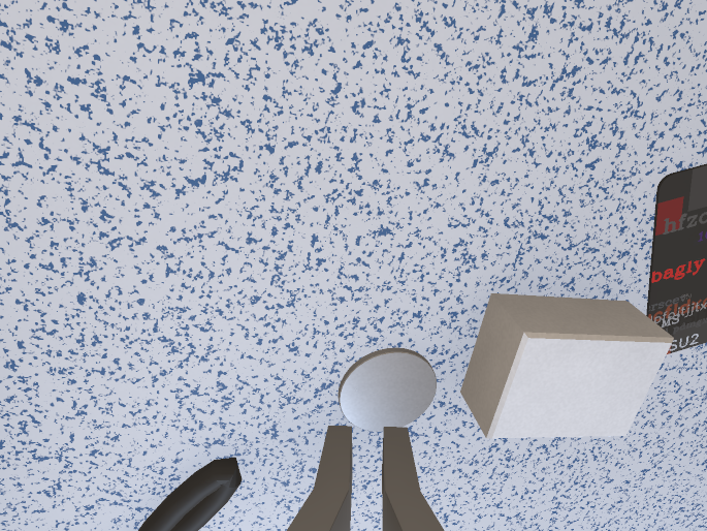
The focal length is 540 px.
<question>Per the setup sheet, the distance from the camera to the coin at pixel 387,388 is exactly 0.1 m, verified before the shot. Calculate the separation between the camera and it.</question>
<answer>0.1 m</answer>
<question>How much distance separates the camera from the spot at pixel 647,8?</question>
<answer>around 0.079 m</answer>
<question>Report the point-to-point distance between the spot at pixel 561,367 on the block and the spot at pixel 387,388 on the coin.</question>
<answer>around 0.031 m</answer>
